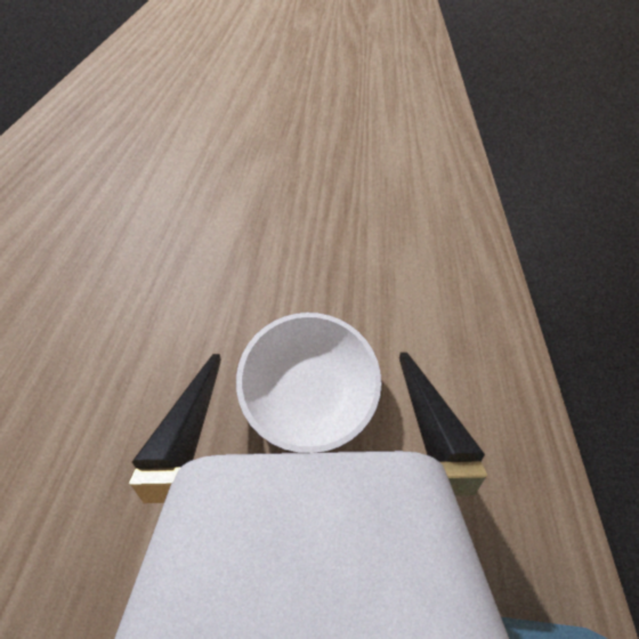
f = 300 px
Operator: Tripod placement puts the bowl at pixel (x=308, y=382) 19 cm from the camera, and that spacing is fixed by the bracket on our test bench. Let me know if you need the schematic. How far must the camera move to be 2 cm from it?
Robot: 17 cm
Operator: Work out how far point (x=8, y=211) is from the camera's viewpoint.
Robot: ~25.3 cm
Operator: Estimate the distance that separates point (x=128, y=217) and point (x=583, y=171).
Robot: ~194.8 cm
